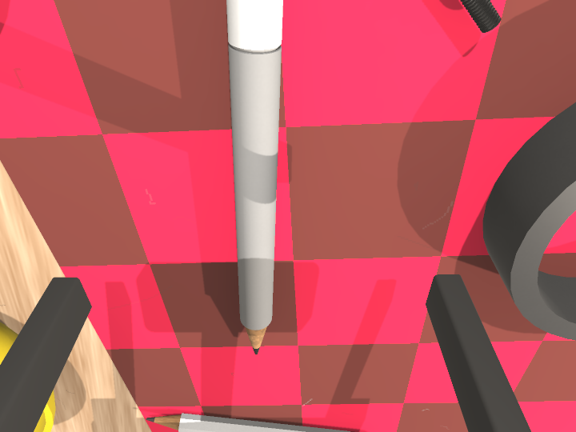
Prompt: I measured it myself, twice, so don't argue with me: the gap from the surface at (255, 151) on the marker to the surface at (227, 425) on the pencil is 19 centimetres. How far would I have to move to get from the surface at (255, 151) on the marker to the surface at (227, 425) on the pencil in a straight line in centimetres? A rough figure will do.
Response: 19 centimetres

